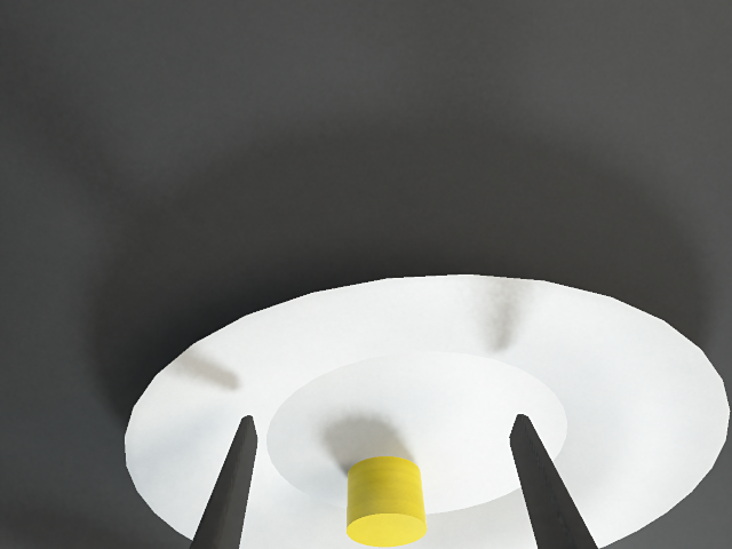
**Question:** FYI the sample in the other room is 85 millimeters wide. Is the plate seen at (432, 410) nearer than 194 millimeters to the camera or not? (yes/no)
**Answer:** Yes

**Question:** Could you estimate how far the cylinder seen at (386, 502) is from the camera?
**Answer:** Roughly 160 millimeters.

